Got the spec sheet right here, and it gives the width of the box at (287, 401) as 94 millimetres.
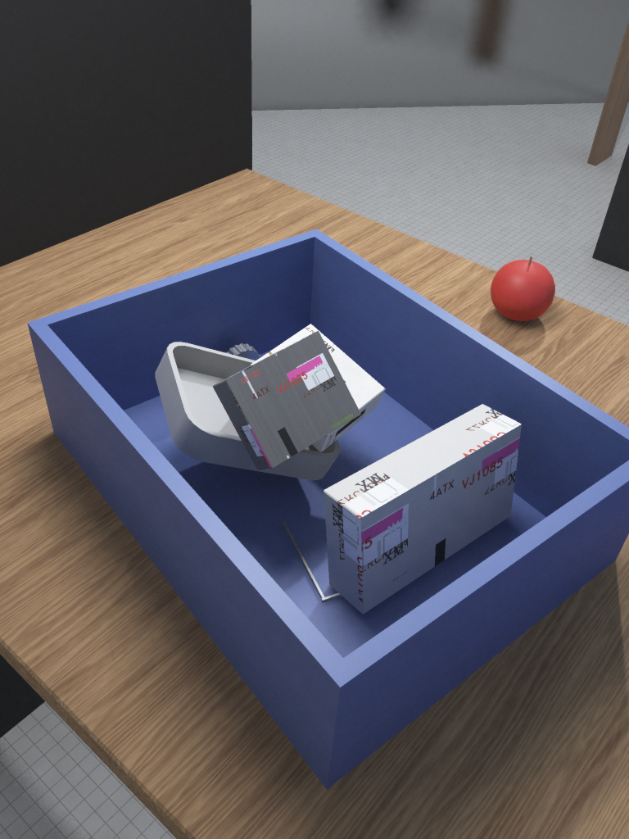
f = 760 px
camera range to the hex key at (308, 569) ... 617 millimetres
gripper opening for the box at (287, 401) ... 94 millimetres
